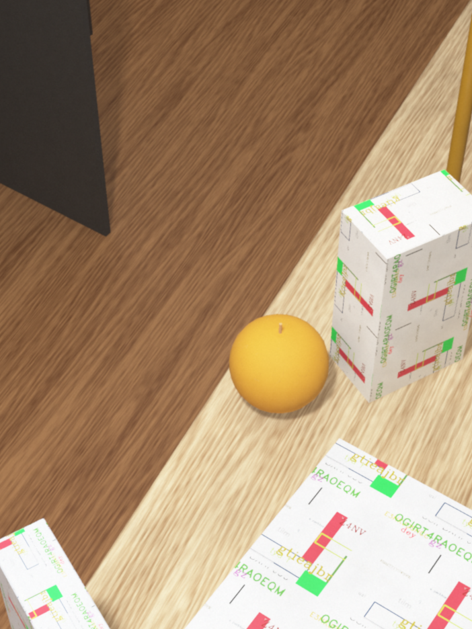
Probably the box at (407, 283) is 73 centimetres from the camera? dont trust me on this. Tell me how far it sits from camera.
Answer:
I'd estimate 93 centimetres.
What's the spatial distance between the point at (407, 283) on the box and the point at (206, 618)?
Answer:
They're about 29 centimetres apart.
